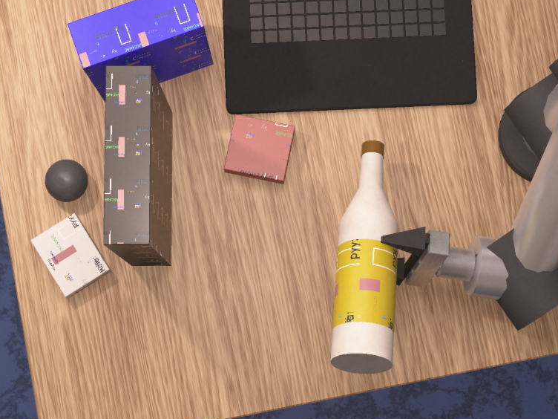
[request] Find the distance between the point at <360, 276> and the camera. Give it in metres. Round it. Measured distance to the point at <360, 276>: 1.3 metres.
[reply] The distance from the camera to the point at <360, 276> is 1.3 metres.
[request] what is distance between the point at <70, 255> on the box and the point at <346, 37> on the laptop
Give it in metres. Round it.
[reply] As the crow flies, the point at <70, 255> on the box to the point at <346, 37> on the laptop is 0.3 metres.
